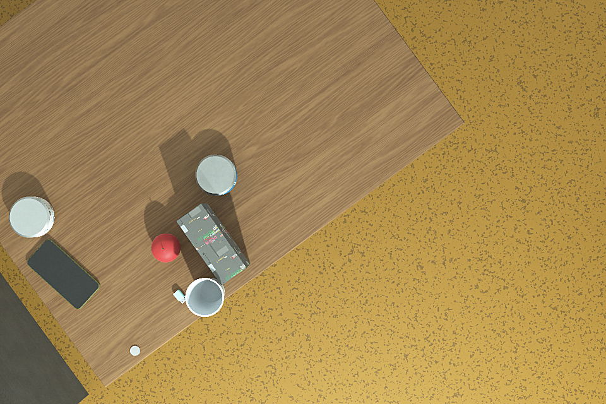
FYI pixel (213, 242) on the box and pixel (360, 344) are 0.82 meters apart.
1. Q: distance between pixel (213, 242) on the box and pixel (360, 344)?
Measured in 3D, the distance from pixel (213, 242) on the box to pixel (360, 344) is 0.82 meters.
